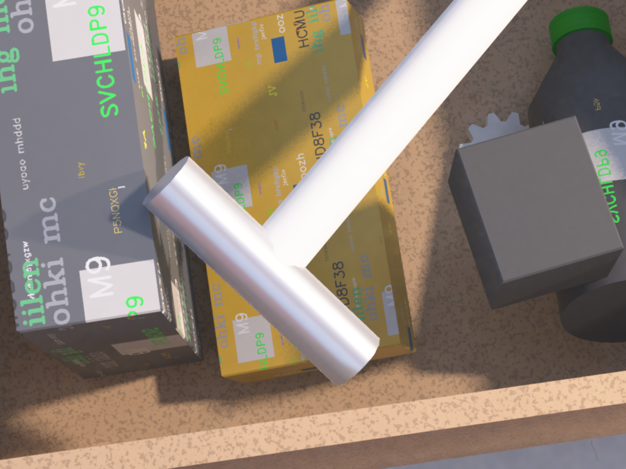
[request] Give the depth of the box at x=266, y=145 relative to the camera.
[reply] 89.4 cm
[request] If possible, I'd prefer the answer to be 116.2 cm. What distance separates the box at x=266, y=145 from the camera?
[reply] 89.4 cm
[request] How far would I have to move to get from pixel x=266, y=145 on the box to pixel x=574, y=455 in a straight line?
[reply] 21.3 cm
